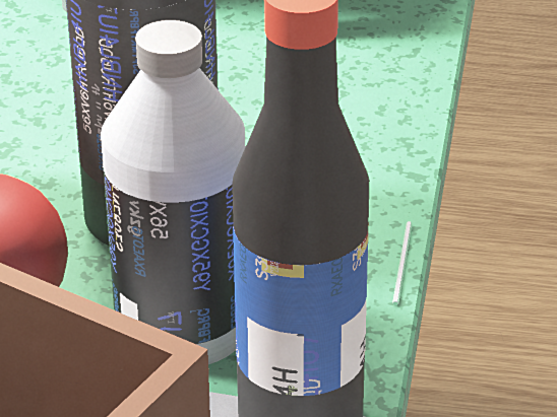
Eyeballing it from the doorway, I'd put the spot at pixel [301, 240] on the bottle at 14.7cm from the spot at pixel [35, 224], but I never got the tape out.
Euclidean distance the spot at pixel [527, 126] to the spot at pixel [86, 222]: 172.4cm
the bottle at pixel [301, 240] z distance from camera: 79.7cm
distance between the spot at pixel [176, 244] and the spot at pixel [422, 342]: 143.2cm
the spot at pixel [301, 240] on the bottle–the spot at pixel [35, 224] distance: 17.8cm
